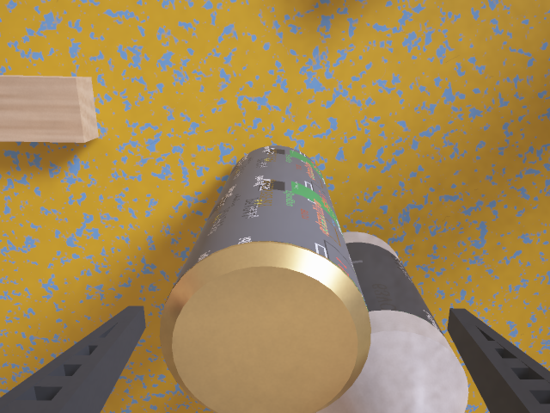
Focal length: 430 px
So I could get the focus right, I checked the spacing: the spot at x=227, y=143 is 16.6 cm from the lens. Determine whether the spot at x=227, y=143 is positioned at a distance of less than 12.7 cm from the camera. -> no
